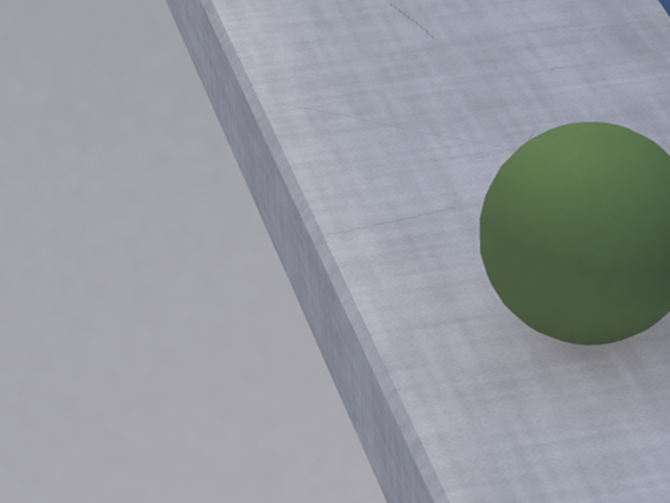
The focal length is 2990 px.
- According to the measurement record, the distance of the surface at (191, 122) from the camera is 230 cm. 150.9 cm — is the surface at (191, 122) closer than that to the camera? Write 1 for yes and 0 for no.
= 0
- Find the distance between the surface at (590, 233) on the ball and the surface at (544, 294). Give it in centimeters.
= 1.3
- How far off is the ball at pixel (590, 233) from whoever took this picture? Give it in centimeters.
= 45.6
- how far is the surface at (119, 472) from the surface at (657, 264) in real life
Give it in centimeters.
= 143.3
